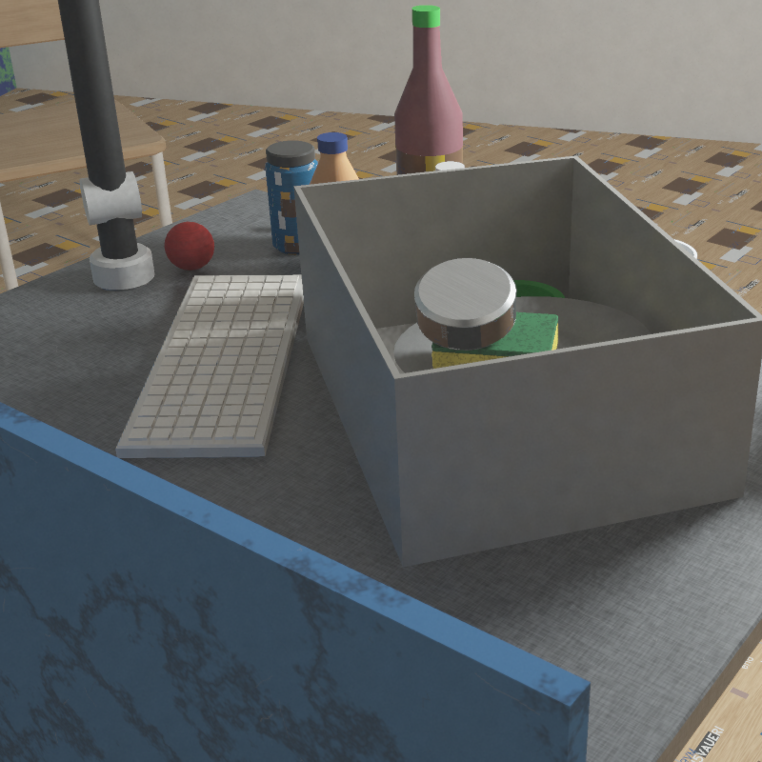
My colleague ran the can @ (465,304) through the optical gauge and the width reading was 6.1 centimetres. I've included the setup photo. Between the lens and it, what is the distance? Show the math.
True size ≈ 6.1 cm (as stated)
Endpoints: (415, 304), (515, 304)
Apparent size = 515 - 415 = 100 px
Focal length ≈ 1190 px
Depth = focal length · true size / apparent size = 1190 · 6.1 / 100 = 72.6 cm
